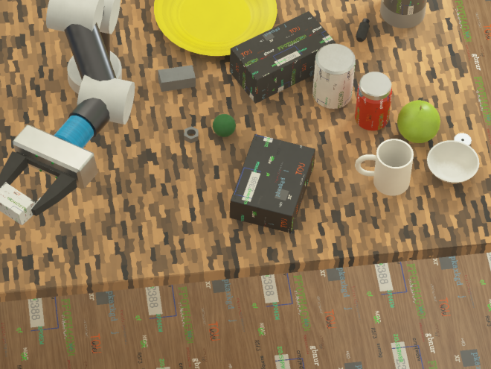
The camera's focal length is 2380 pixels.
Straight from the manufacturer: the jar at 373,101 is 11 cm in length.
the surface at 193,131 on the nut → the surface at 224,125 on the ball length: 6 cm
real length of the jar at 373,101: 11 cm
